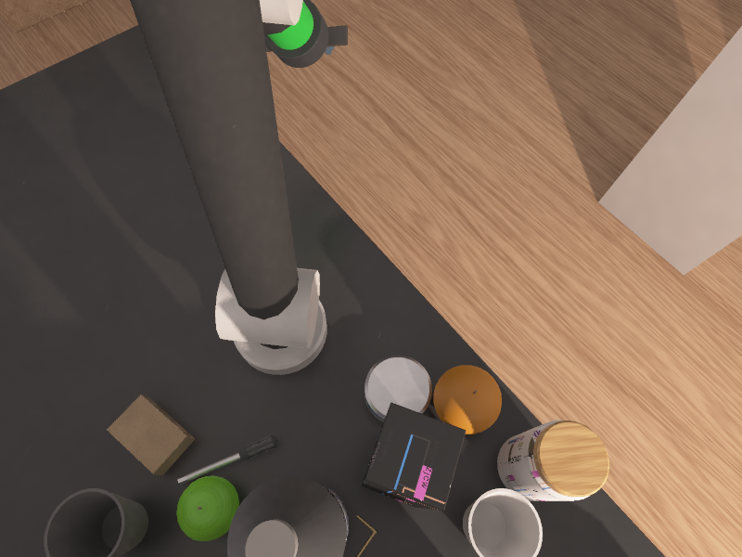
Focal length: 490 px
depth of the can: 62 cm.
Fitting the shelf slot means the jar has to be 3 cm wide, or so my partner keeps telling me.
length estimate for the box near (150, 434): 8 cm.
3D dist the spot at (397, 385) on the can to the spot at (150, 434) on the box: 30 cm.
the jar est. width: 8 cm.
